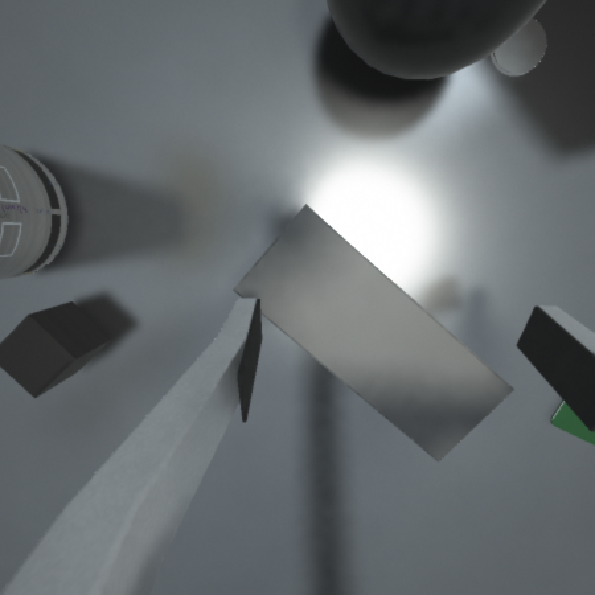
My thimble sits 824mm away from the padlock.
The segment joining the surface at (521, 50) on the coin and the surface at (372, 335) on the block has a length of 121mm.
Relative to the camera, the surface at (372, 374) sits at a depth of 113mm.
